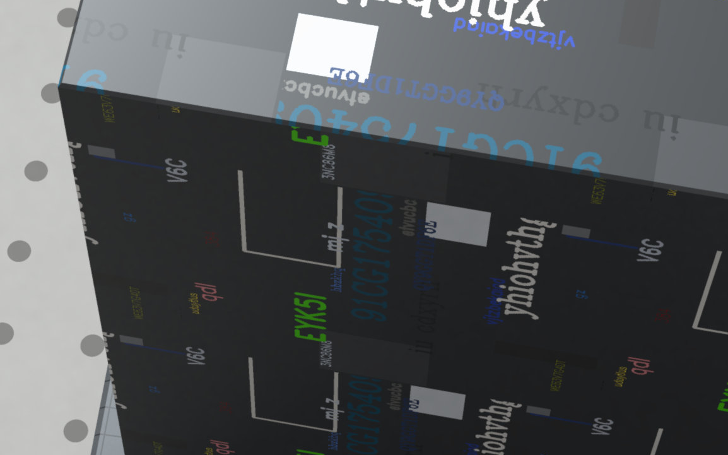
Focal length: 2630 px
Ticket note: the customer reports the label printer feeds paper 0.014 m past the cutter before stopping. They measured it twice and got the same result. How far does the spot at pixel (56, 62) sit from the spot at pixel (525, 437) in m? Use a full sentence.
As the crow flies, the spot at pixel (525, 437) to the spot at pixel (56, 62) is 1.122 m.
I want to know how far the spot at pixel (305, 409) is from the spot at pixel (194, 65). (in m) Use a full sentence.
The segment joining the spot at pixel (305, 409) and the spot at pixel (194, 65) has a length of 0.163 m.
